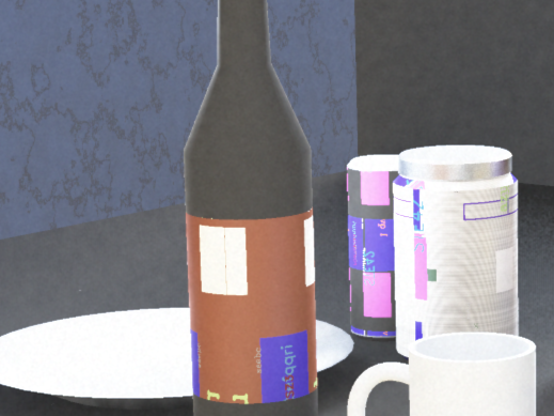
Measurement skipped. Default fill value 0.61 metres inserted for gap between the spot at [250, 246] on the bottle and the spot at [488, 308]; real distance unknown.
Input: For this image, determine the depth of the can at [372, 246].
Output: Approximately 1.52 metres.
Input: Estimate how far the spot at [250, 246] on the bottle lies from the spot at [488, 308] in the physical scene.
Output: Approximately 0.29 metres.
